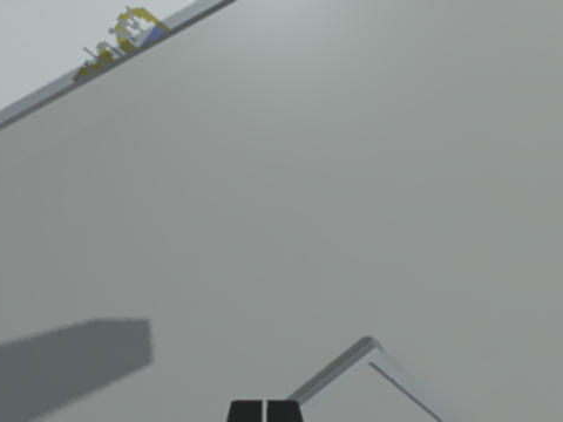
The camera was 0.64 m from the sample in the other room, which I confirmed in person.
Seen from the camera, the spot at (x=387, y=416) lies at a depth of 0.174 m.
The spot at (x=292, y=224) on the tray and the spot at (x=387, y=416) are 0.06 m apart.
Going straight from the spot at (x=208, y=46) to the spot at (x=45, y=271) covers 0.065 m.
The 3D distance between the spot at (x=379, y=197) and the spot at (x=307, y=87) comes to 0.029 m.
